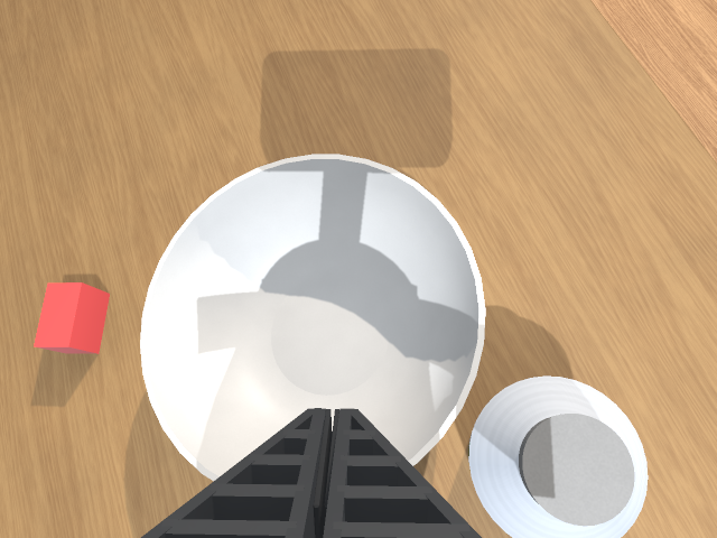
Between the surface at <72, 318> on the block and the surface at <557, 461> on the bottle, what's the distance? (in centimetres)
Just about 29 cm.

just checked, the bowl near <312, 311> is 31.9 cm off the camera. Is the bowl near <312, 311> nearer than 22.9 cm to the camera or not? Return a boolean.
false

